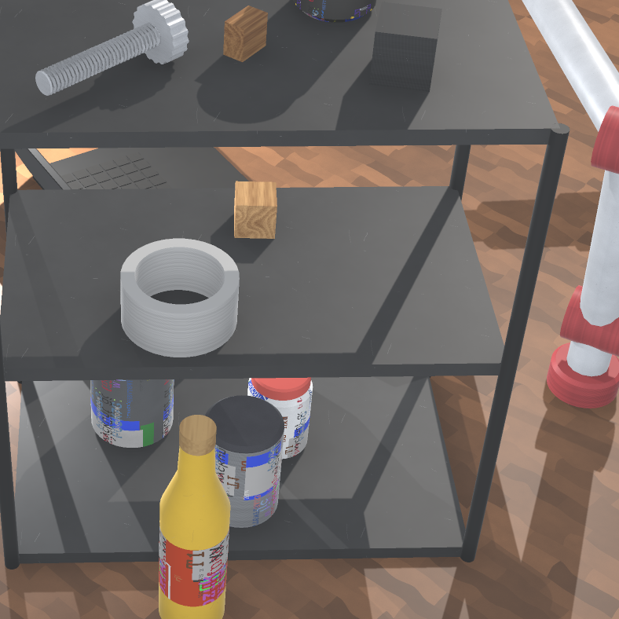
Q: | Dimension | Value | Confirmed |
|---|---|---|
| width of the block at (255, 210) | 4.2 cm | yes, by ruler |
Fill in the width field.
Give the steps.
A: True size ≈ 4.2 cm (given)
There's nothing to calculate: the width is 4.2 cm.
